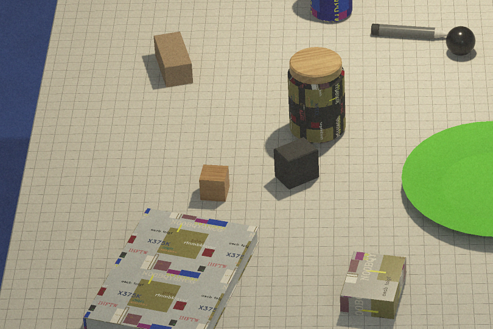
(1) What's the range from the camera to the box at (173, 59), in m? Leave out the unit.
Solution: 3.18
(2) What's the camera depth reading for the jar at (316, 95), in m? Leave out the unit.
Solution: 3.01
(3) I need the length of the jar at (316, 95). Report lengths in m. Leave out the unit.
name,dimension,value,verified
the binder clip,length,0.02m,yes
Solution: 0.13
